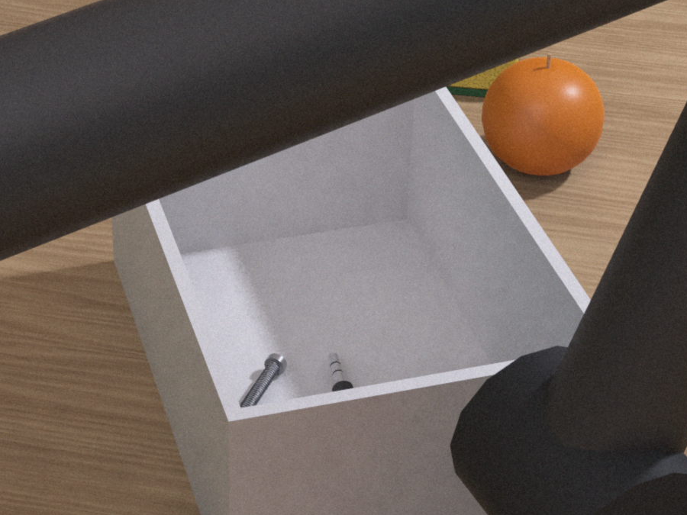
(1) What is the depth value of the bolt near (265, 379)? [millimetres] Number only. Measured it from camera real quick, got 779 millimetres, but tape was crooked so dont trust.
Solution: 1032
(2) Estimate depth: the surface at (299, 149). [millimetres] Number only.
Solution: 1124
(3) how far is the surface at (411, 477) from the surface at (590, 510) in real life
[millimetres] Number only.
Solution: 184
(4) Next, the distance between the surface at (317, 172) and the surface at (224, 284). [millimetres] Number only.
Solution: 93
